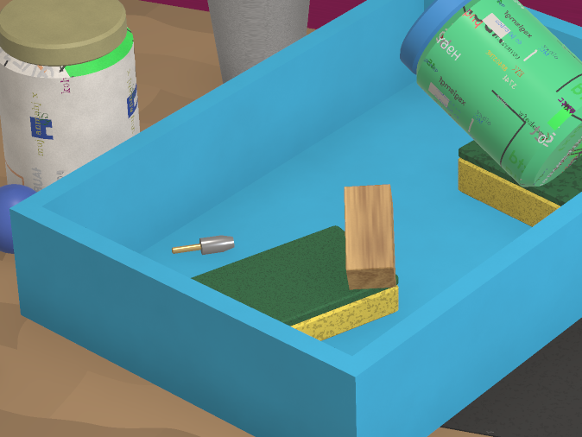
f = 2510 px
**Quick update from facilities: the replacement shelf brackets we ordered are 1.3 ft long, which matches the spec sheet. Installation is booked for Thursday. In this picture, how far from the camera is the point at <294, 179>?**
Around 5.3 ft.

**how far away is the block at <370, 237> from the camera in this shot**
Looks like 4.7 ft.

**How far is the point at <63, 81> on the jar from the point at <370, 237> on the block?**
About 0.7 ft, straight-line.

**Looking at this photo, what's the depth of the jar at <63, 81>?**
Approximately 4.9 ft.

